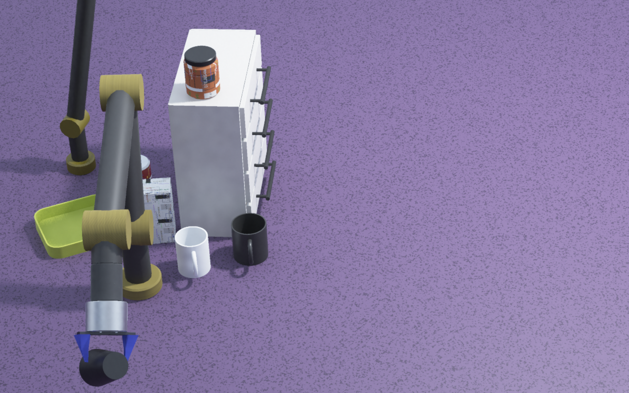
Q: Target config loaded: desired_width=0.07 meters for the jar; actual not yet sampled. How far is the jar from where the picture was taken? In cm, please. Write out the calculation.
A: Physical size ≈ 8.1 cm
Edges: (184, 73), (219, 71)
Size in the image = √((219 − 184)² + (73 − 71)²) = 35 px
Focal length ≈ 1500 px
Distance from the camera = focal length × physical size ÷ size in the image = 1500 × 8.1 ÷ 35 = 347.1 cm
